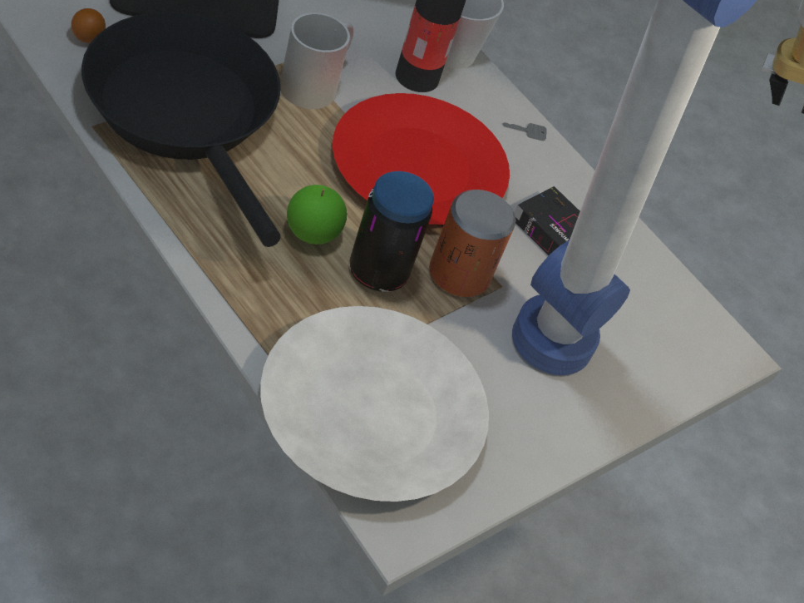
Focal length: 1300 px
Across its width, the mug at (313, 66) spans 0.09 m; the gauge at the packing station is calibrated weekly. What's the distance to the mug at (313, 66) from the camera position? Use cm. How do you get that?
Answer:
True size = 9.0 cm (as stated)
Edge pixels: (286, 52), (341, 68)
Size in the image = √((341 − 286)² + (68 − 52)²) = 57 px
Distance from the camera = focal length × true size / size in the image = 1300 × 9.0 / 57 = 205.3 cm
